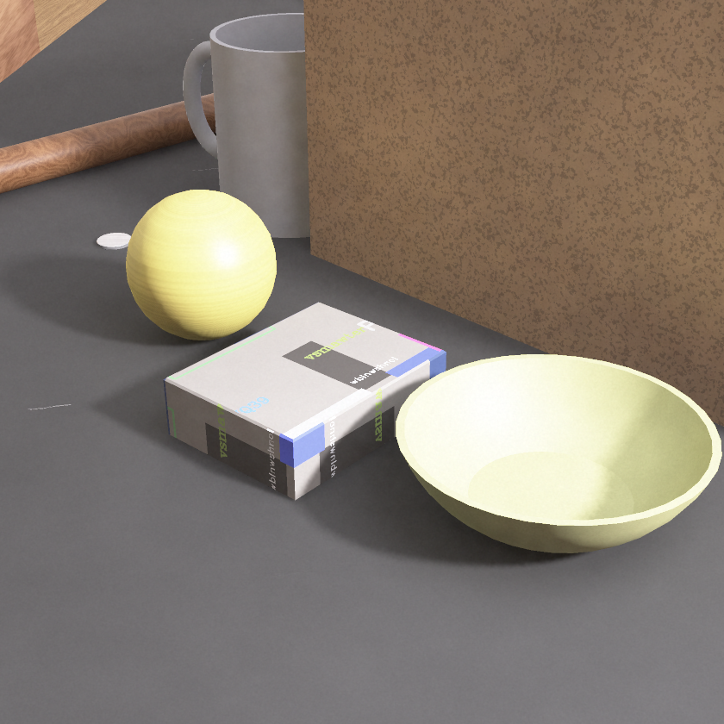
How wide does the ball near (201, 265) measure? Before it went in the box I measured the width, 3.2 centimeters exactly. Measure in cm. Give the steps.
Actual size ≈ 3.2 cm (given)
So the width is 3.2 cm.
